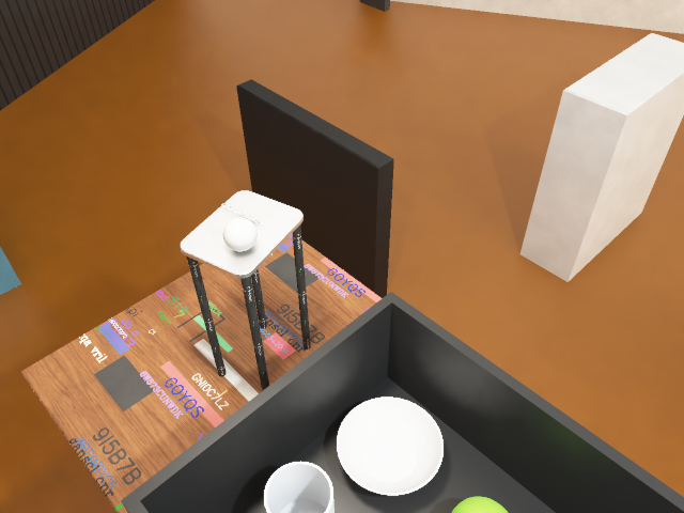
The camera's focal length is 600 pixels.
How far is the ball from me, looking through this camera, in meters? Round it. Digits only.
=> 0.69
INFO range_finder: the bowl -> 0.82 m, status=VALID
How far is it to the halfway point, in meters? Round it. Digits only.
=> 0.41
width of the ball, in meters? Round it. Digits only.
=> 0.04
